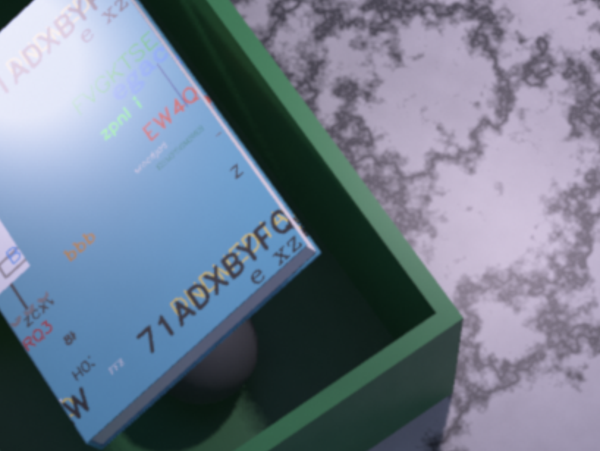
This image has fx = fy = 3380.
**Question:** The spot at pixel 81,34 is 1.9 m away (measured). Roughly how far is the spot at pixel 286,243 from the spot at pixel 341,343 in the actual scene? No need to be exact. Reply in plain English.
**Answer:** From the spot at pixel 286,243 to the spot at pixel 341,343 it is 0.2 m.

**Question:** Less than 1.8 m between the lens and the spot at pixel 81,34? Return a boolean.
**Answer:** False

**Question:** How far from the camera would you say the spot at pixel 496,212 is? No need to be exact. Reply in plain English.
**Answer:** The spot at pixel 496,212 sits 2 m from the camera.

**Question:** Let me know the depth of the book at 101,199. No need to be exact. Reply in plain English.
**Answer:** The camera is separated from the book at 101,199 by 1.9 m.

